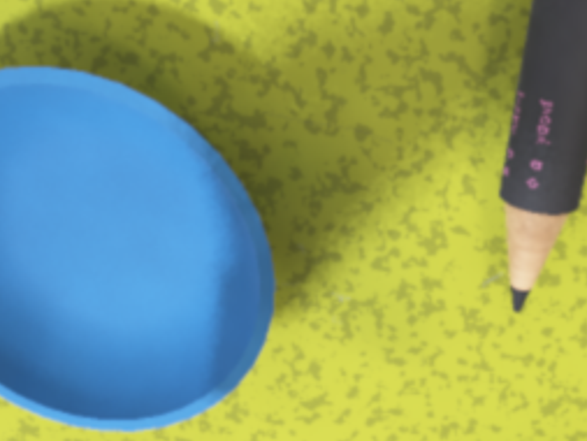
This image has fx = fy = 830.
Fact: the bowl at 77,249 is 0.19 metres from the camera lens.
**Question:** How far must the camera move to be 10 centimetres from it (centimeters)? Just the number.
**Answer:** 9

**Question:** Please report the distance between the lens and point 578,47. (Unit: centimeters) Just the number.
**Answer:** 14.1

